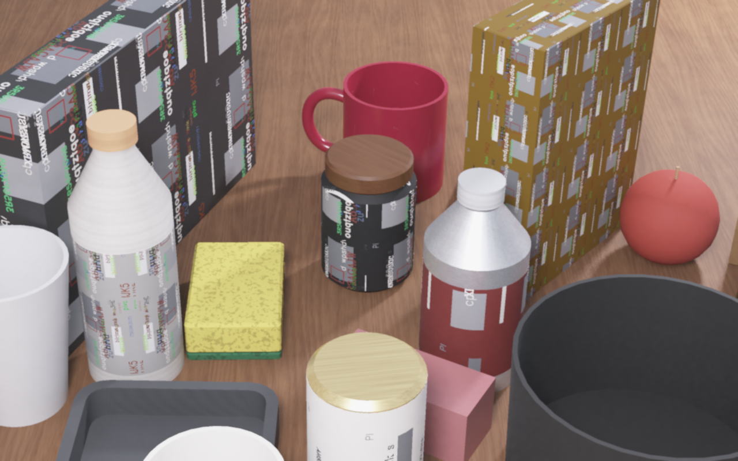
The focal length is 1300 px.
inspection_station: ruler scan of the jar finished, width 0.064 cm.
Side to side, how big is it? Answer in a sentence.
0.064 cm can't be right. It looks like about 6.8 cm.
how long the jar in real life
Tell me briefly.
close to 11.6 cm
